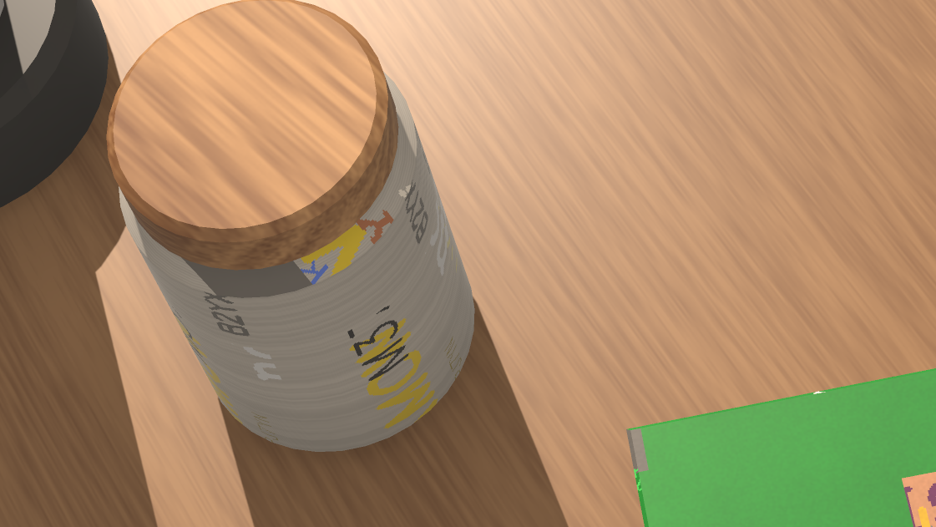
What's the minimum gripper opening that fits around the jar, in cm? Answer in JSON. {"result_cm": 6.2}
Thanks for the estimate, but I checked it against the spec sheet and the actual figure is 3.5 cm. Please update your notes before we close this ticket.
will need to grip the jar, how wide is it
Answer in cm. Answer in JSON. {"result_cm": 3.5}
